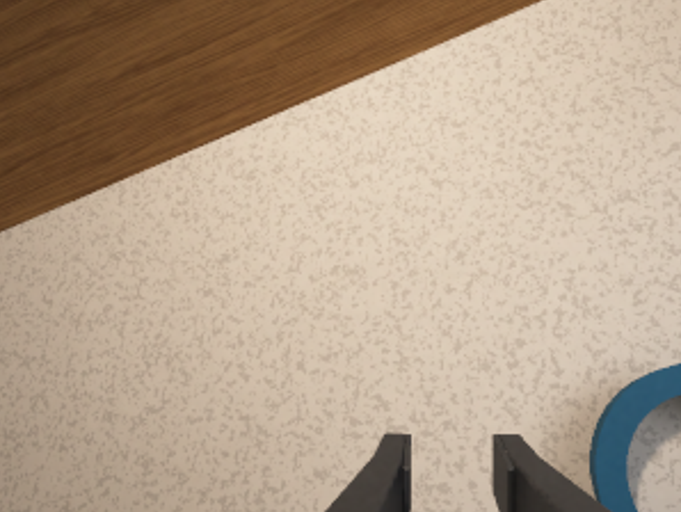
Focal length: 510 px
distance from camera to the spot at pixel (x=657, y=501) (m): 0.227
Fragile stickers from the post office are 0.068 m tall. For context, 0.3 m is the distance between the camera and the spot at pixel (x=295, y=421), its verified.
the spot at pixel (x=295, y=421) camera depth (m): 0.3
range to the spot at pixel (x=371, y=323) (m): 0.302
